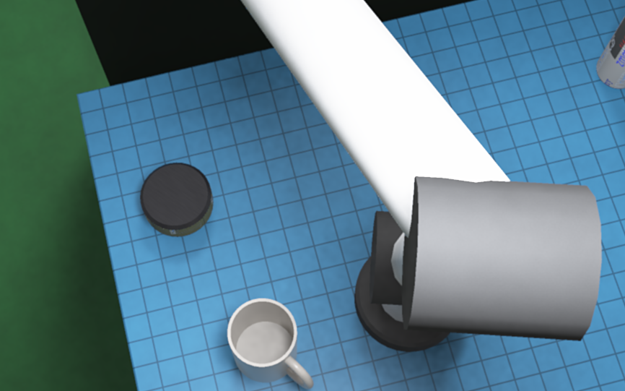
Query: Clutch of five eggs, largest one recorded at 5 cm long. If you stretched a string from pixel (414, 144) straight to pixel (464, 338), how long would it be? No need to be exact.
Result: Approx. 57 cm.
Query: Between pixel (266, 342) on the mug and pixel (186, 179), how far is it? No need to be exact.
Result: Approx. 21 cm.
